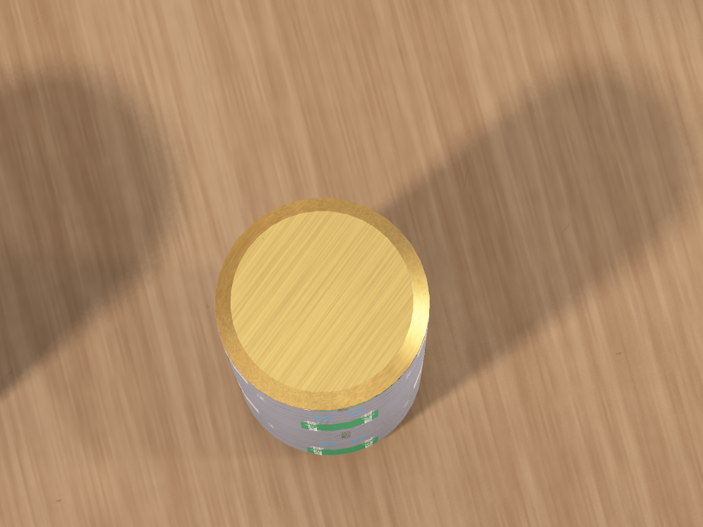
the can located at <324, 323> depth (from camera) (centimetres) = 72.4
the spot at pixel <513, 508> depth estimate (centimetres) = 85.1
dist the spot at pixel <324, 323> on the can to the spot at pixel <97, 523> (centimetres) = 15.6
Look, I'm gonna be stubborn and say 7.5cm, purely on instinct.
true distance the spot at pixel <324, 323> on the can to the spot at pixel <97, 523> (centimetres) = 15.6
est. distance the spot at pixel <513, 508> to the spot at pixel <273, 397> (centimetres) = 14.7
